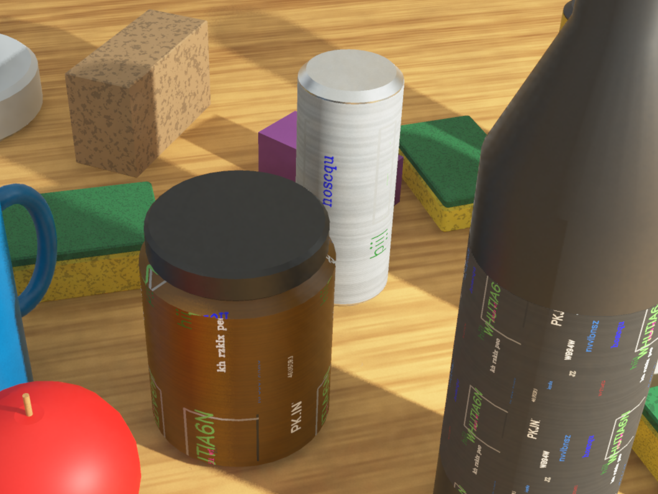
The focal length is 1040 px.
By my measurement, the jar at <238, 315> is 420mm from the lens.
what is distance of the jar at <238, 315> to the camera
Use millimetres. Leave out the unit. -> 420
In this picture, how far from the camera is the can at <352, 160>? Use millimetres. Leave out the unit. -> 514
